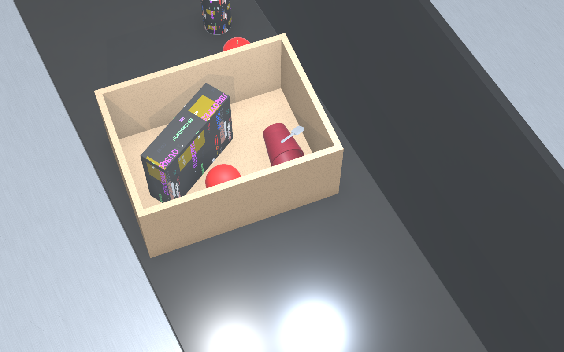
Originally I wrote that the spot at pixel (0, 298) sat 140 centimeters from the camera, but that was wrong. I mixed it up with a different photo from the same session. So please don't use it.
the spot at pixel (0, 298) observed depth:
238 centimeters.
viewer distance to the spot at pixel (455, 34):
179 centimeters.
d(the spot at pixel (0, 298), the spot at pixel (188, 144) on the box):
98 centimeters.
